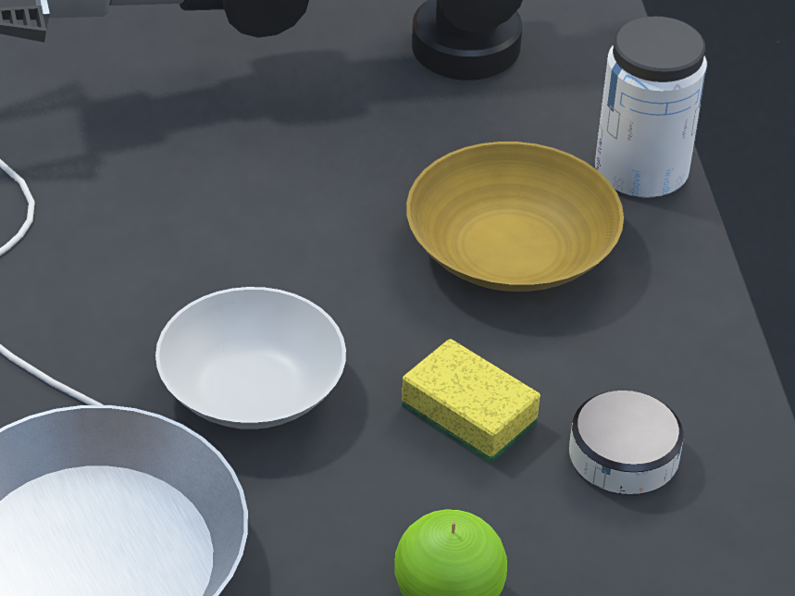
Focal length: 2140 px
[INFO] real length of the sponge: 0.1 m.
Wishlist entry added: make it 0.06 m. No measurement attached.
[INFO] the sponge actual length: 0.1 m.
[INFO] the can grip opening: 0.08 m.
